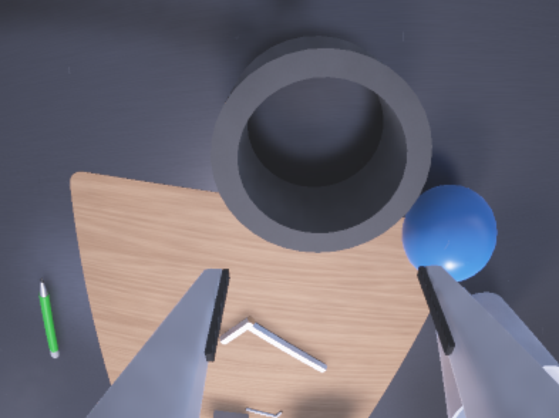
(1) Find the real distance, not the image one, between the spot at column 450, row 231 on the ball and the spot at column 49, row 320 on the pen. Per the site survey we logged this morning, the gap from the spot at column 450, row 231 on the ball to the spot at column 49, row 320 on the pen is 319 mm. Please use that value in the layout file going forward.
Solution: 319 mm.
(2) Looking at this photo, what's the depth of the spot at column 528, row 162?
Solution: ~220 mm.
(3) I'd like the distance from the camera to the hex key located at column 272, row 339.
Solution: ~292 mm.
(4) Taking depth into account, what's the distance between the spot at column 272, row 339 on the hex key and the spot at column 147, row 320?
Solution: ~100 mm.
